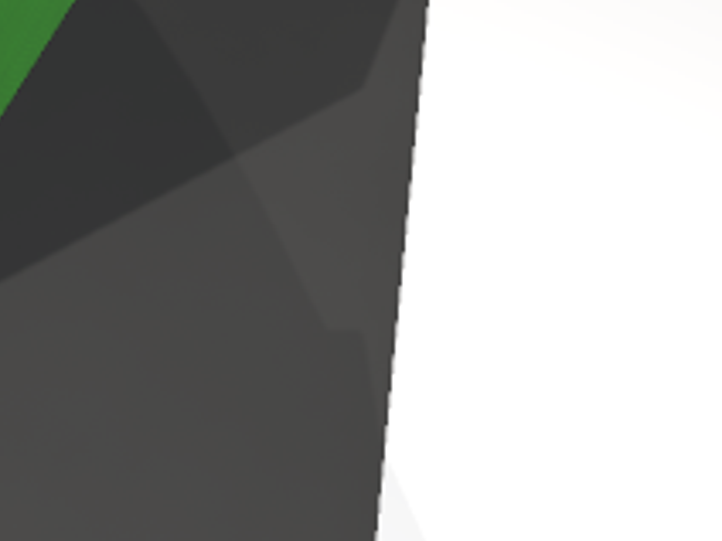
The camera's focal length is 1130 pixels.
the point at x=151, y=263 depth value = 272 mm
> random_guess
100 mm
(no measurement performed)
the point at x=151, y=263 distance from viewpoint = 272 mm
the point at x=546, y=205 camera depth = 290 mm
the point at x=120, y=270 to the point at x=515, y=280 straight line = 95 mm
